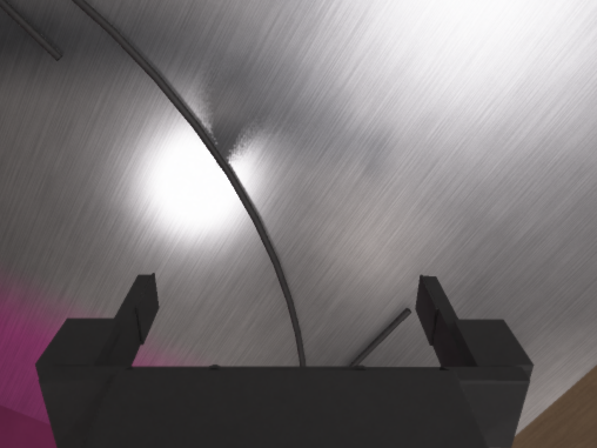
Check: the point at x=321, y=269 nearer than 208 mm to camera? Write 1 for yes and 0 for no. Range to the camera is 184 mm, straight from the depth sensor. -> 1
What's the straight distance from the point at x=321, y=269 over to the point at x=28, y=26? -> 121 mm
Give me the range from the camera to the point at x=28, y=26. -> 147 mm
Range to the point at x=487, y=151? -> 164 mm
